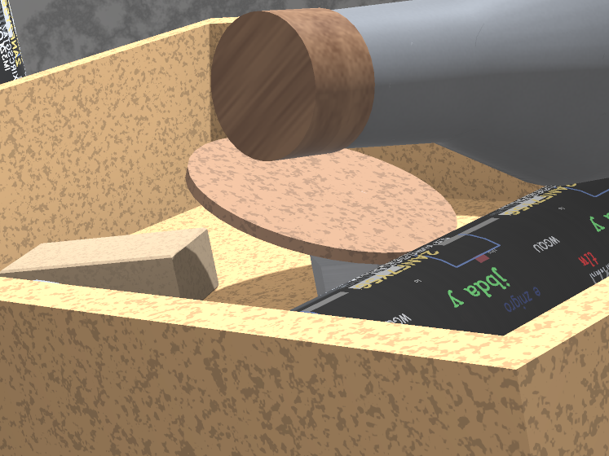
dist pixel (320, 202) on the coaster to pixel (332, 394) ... 257 millimetres
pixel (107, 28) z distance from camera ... 3354 millimetres
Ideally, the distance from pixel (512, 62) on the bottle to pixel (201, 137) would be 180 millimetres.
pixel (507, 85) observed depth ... 383 millimetres
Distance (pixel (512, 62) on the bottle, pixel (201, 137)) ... 371 millimetres
